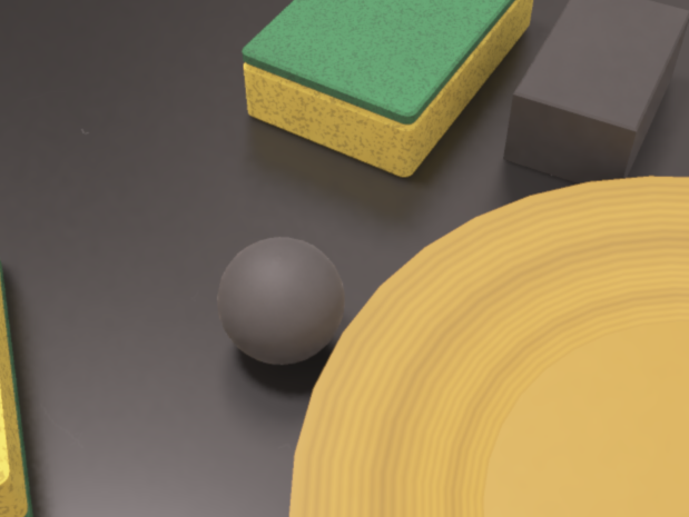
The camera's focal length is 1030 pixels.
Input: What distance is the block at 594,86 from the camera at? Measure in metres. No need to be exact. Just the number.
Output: 0.37
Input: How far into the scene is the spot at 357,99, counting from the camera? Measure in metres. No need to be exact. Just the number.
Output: 0.37
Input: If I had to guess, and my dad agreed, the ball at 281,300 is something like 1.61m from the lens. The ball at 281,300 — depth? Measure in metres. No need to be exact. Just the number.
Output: 0.3
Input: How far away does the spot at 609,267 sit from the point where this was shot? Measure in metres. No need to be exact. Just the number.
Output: 0.34
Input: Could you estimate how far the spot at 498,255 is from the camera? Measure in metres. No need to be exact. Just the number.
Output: 0.34
